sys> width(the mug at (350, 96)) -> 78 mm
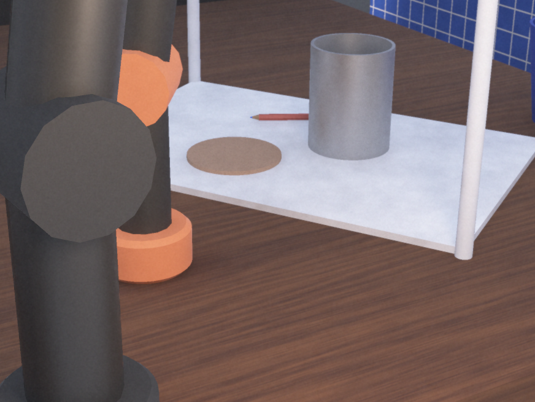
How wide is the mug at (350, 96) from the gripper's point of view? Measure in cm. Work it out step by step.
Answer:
True size = 7.8 cm (given)
So the width is 7.8 cm.
